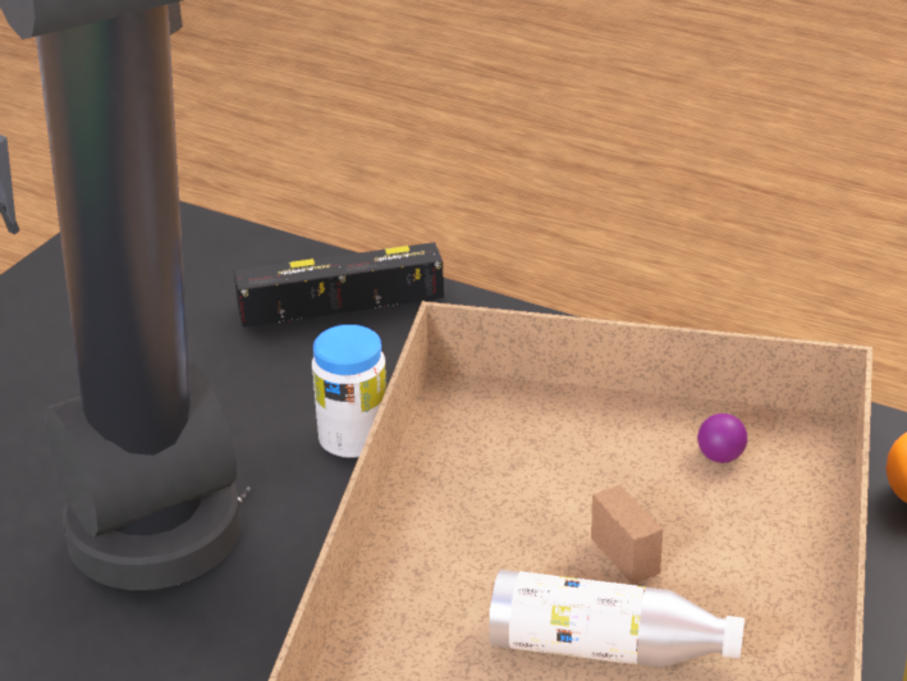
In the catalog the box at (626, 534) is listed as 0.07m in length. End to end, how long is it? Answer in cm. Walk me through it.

Real span ≈ 7.0 cm (given)
No estimate is needed, so the answer is 7.0 cm.
